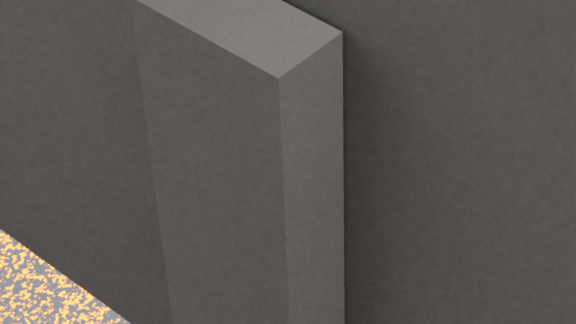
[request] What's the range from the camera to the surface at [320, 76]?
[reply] 375 millimetres
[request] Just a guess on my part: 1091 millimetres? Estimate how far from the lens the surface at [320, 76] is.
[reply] 375 millimetres
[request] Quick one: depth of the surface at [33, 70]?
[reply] 511 millimetres
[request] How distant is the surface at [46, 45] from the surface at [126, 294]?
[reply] 115 millimetres
